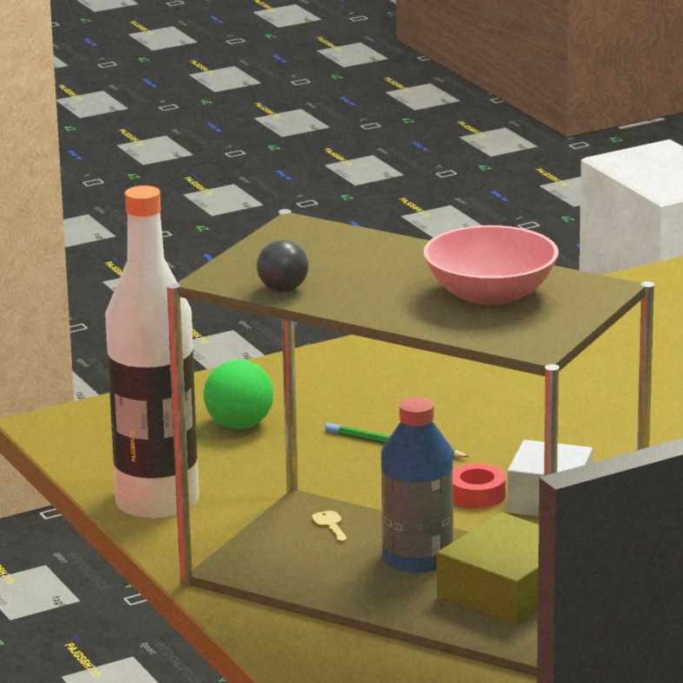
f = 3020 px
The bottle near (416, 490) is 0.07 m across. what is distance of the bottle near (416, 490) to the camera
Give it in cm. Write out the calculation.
Physical span = 7.0 cm, as given
Endpoints: (381, 484), (452, 484)
Span in the image = 452 - 381 = 71 px
Depth = focal length * physical span / span in the image = 3020 * 7.0 / 71 = 297.7 cm
